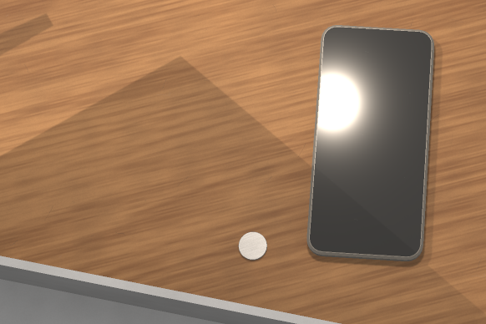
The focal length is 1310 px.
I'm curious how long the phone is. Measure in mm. approx. 154 millimeters
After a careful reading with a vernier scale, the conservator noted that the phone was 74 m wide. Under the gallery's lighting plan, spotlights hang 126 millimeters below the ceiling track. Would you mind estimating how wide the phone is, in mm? 74 m can't be right. It looks like about 74 millimeters.
